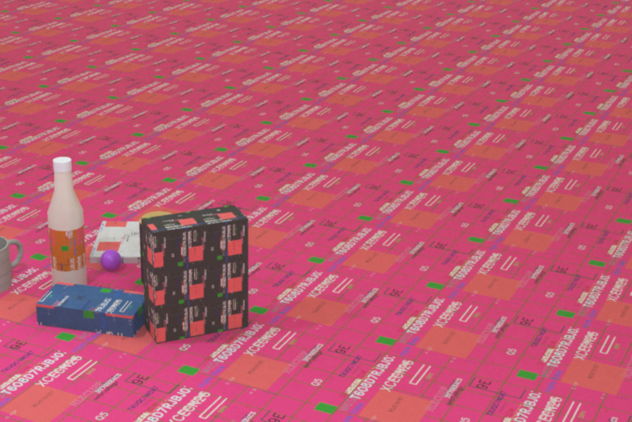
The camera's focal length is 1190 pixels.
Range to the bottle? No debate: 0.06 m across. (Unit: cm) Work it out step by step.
Physical span = 6.0 cm, as given
Endpoints: (48, 222), (83, 220)
Span in the image = sqrt((83 - 48)^2 + (222 - 220)^2) = 35 px
Distance from the camera = focal length * physical span / span in the image = 1190 * 6.0 / 35 = 204.0 cm
